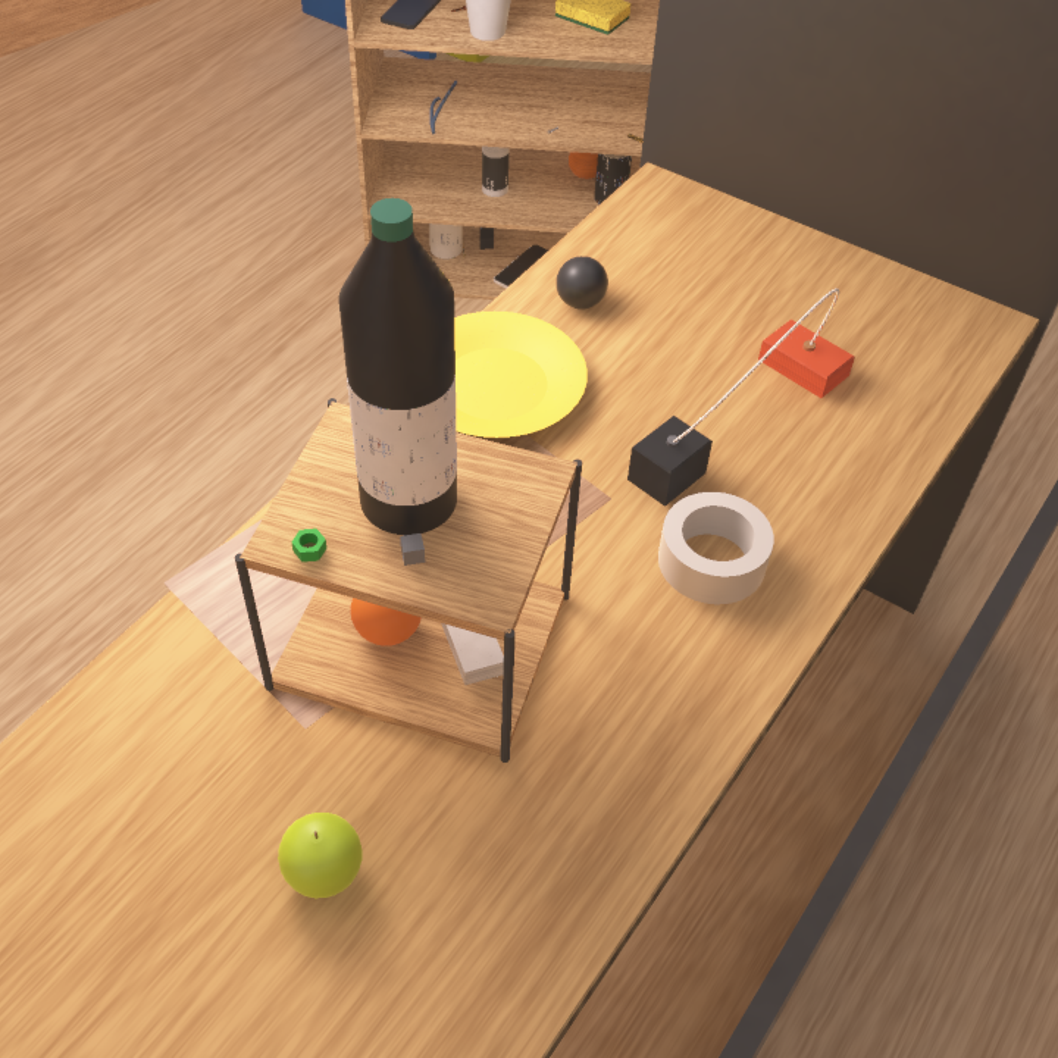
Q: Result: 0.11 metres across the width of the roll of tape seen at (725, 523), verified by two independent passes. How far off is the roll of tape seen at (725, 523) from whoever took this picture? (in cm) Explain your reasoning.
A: Actual size = 11.0 cm (as stated)
Endpoints: (662, 535), (768, 561)
Size in the image = √((768 - 662)² + (561 - 535)²) = 109 px
Focal length ≈ 1250 px
Distance from the camera = focal length · actual size / size in the image = 1250 · 11.0 / 109 = 126.1 cm
